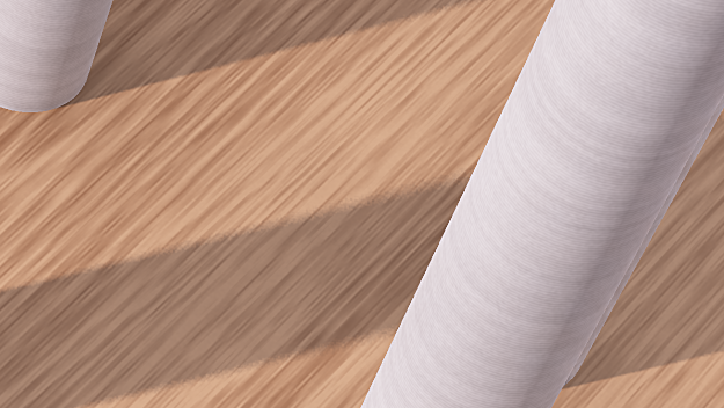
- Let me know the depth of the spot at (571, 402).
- It's about 75.7 centimeters away.
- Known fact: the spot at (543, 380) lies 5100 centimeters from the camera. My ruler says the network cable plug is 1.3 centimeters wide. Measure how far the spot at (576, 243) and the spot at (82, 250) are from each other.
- About 20.6 centimeters.
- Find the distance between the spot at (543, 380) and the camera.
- It looks closer to 59.2 centimeters, so I'd double-check that 5100 centimeters.
